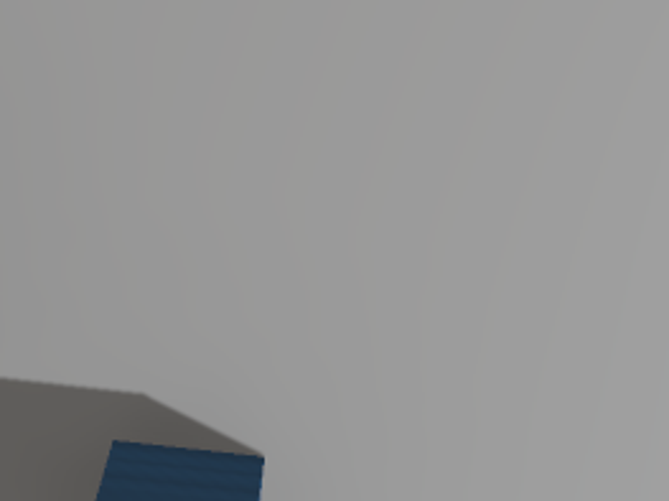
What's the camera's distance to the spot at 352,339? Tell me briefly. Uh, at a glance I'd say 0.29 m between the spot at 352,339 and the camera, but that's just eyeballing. Roughly 0.244 m from the viewpoint.
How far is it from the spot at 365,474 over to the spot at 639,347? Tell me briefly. Looks like 0.043 m.
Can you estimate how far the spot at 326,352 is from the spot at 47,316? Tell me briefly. roughly 0.039 m
